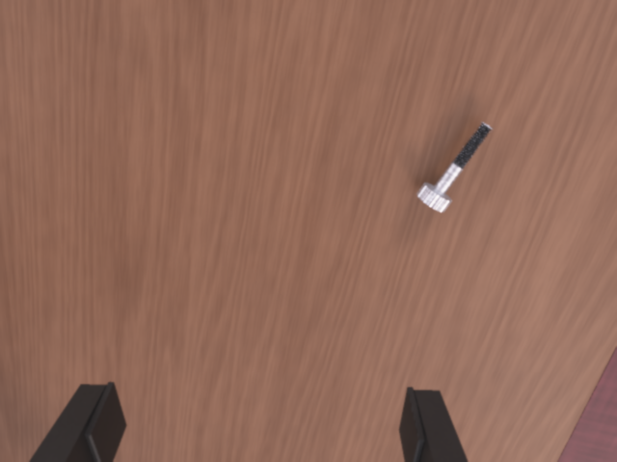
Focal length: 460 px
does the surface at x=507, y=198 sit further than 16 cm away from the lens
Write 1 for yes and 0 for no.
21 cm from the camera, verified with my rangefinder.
1
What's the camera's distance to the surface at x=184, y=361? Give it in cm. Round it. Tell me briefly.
It's 27 cm away.
